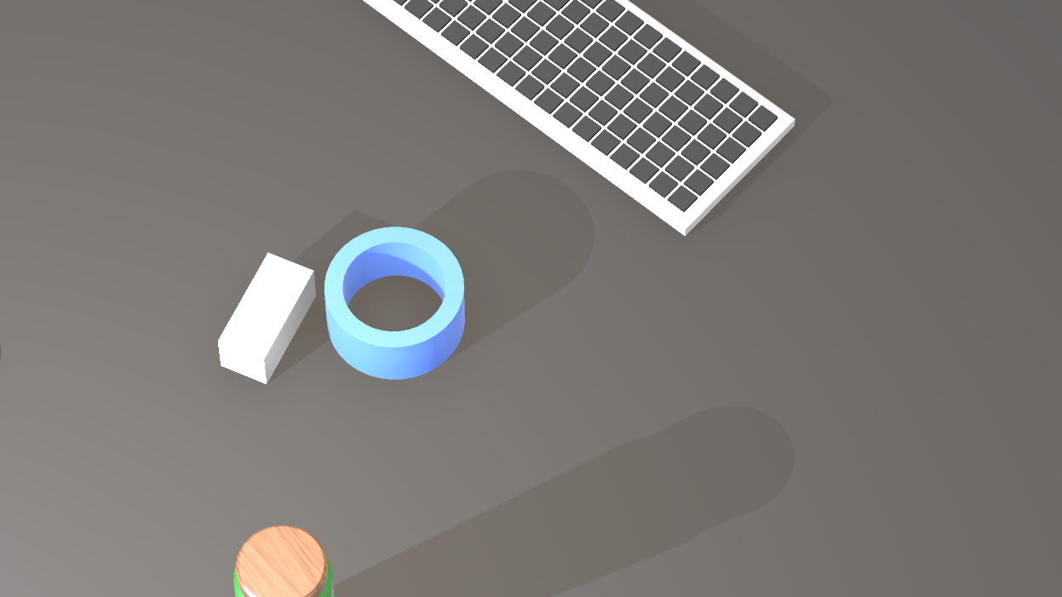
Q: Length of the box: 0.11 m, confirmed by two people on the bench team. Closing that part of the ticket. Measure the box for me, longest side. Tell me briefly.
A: 0.11 m.
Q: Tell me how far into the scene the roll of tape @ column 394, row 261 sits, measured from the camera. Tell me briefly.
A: 3.69 m from the camera.
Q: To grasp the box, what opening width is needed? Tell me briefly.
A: 0.06 m wide.
